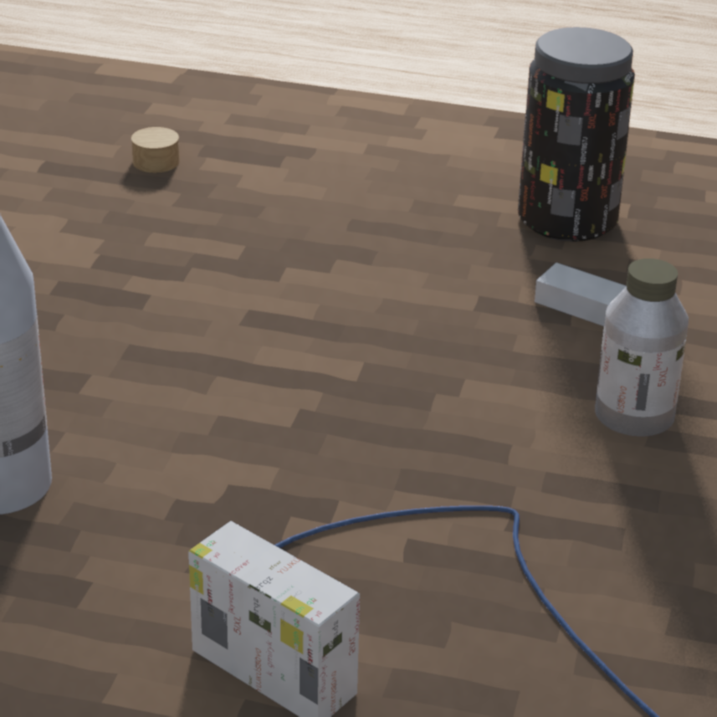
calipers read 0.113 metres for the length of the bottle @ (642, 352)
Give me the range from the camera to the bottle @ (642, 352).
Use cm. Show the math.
Actual span ≈ 11.3 cm, as given
Edge pixels: (632, 435), (654, 258)
Apparent span = √((654 − 632)² + (435 − 258)²) = 178 px
Focal length ≈ 1710 px
Depth = focal length × actual span ÷ apparent span = 1710 × 11.3 ÷ 178 = 108.6 cm
